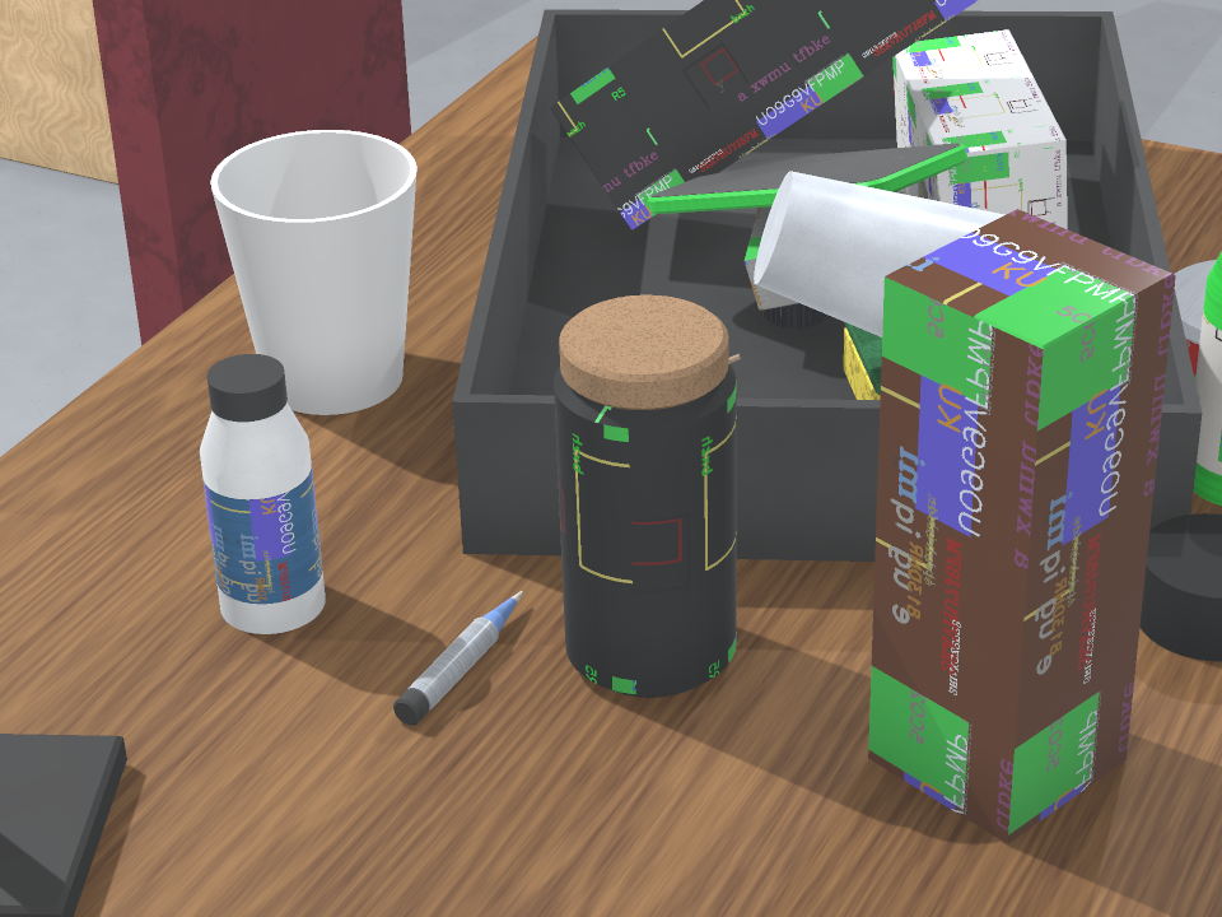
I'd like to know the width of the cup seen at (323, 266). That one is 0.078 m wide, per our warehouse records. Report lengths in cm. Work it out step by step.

Real size = 7.8 cm (as stated)
There's nothing to calculate: the width is 7.8 cm.
